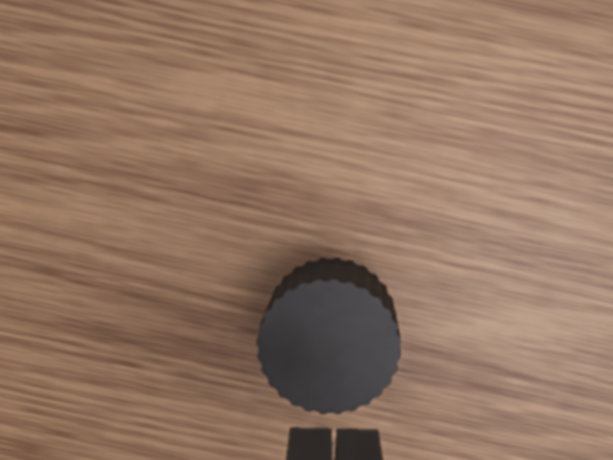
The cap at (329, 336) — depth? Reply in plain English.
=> The camera depth at the cap at (329, 336) is 137mm.
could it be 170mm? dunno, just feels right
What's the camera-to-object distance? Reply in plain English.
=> The camera is separated from the cap at (329, 336) by 137mm.
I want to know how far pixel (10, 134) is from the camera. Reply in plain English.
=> The distance between the lens and pixel (10, 134) is 151mm.
